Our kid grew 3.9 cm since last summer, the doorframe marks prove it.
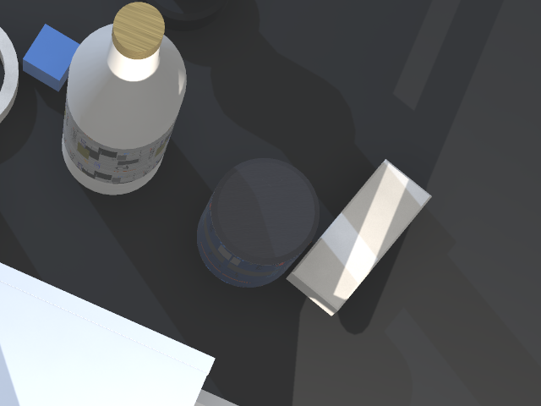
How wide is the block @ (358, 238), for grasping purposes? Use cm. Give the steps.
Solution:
Depth ≈ 131.3 cm
Edges: (335, 218), (382, 257)
Size in pixels = sqrt((382 - 335)^2 + (257 - 218)^2) = 61 px
Focal length ≈ 1830 px
Physical size = depth * size in pixels / focal length = 131.3 * 61 / 1830 = 4.4 cm
